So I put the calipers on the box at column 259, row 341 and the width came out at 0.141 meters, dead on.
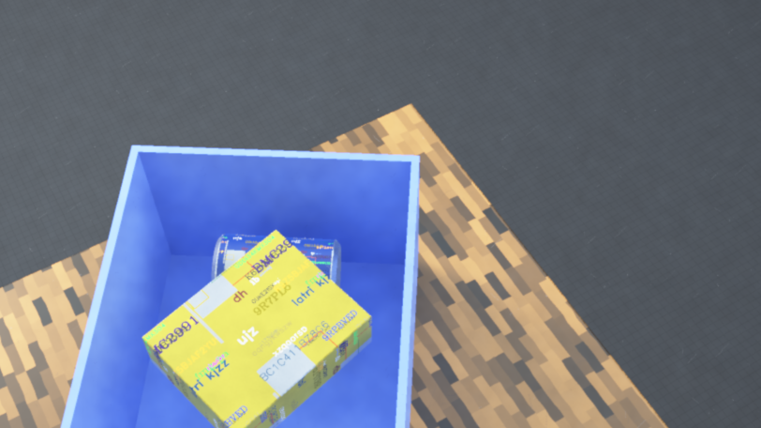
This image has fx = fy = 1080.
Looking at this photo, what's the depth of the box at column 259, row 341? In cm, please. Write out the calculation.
True size = 14.1 cm (your figure)
Endpoints: (188, 400), (326, 276)
Apparent size = sqrt((326 - 188)**2 + (400 - 276)**2) = 186 px
Distance = focal length * true size / apparent size = 1080 * 14.1 / 186 = 81.9 cm
